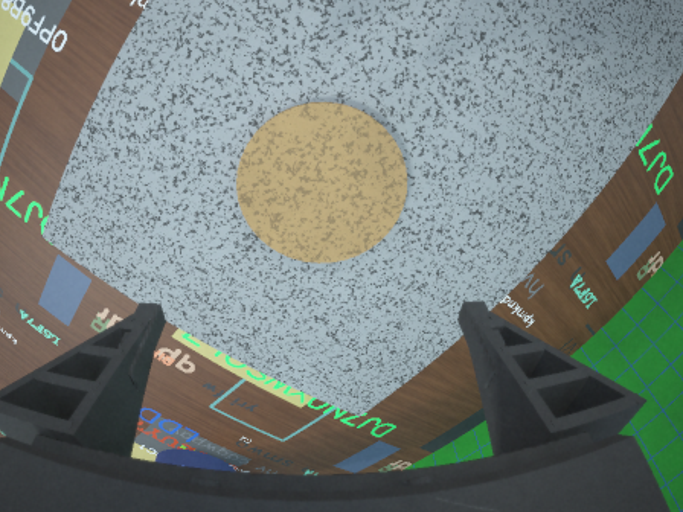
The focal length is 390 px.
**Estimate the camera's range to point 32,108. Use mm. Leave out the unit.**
163

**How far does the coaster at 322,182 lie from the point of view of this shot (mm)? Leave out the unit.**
195

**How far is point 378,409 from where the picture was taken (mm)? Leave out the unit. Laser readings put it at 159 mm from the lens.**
159

